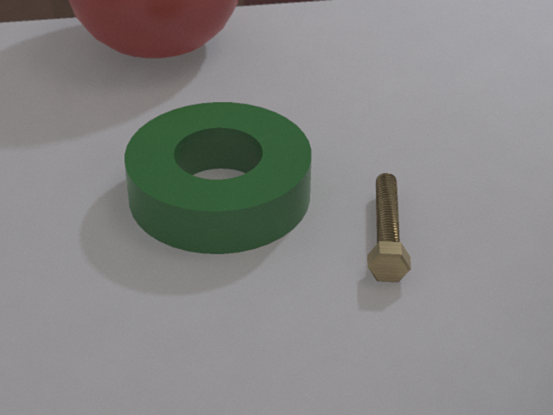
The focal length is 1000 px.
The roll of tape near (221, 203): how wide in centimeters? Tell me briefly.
Approximately 6.4 cm.
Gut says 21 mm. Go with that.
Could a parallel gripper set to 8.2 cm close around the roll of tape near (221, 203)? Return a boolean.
true
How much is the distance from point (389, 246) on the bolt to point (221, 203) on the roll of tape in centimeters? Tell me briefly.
That's roughly 5.8 cm.
